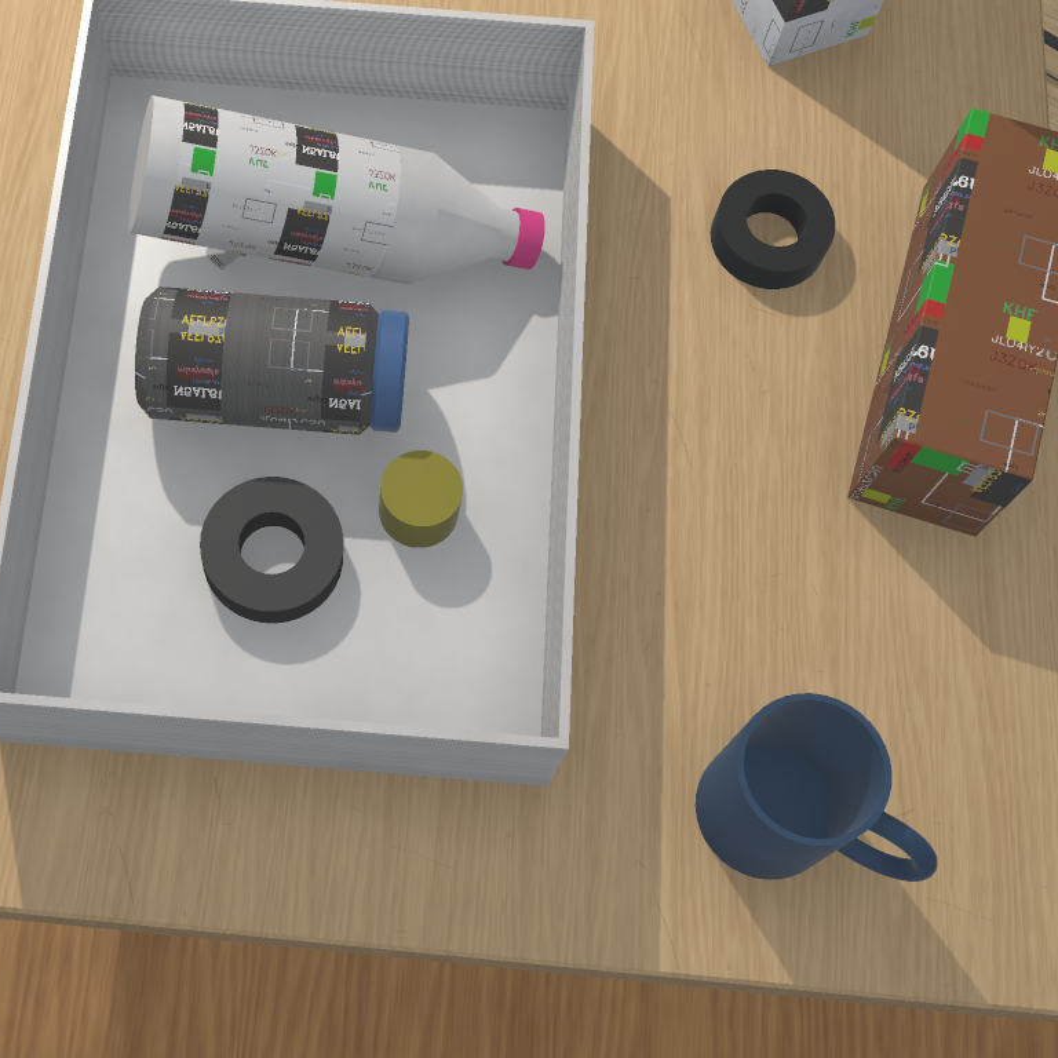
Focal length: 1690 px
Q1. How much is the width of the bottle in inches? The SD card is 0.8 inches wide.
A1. 2.6 inches

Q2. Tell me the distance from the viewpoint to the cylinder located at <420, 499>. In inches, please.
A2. 32 inches

